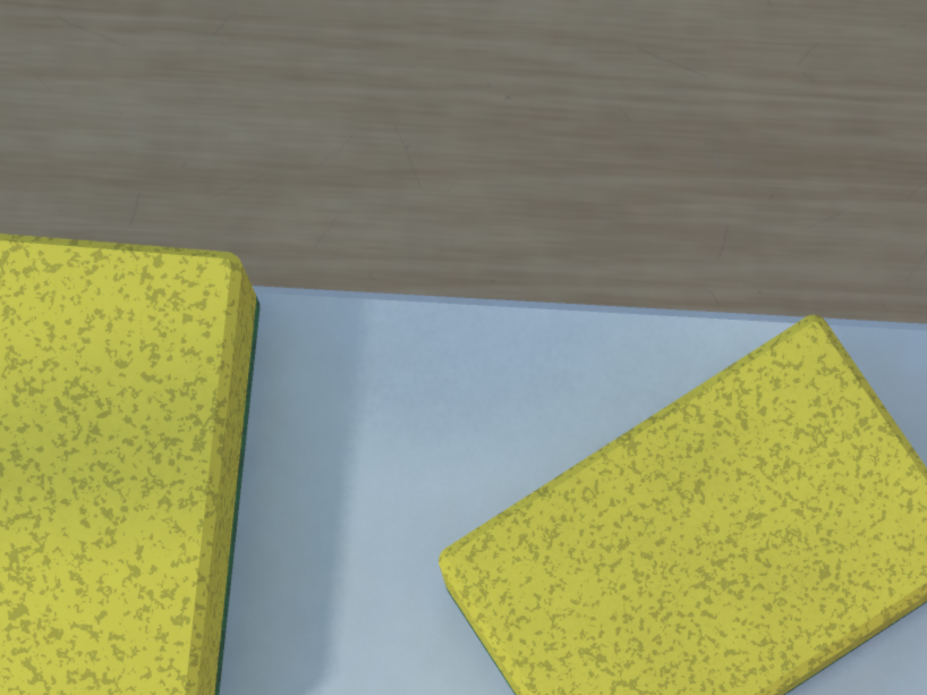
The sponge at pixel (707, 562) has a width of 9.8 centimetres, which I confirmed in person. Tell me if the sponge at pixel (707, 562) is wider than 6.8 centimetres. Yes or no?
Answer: yes
